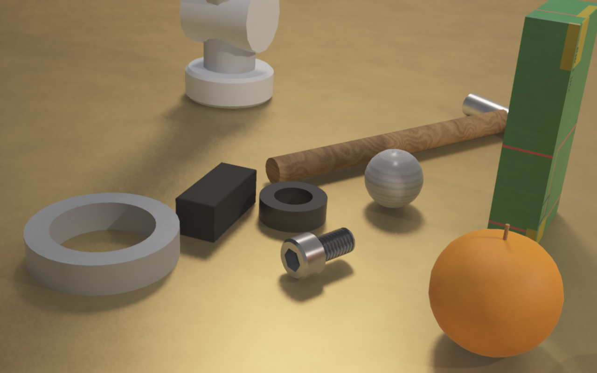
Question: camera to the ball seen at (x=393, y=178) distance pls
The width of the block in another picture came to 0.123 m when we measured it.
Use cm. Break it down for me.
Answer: Actual size ≈ 4.9 cm
Endpoints: (364, 178), (423, 178)
Apparent size = 423 - 364 = 59 px
Focal length ≈ 770 px
Distance = focal length × actual size / apparent size = 770 × 4.9 / 59 = 63.9 cm
